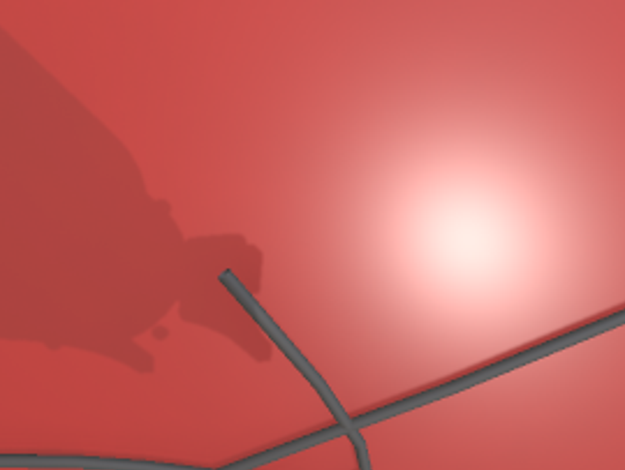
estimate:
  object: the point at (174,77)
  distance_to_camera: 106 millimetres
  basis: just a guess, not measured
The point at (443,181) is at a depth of 184 millimetres.
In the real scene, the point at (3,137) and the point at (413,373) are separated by 144 millimetres, point to point.
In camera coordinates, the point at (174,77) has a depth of 166 millimetres.
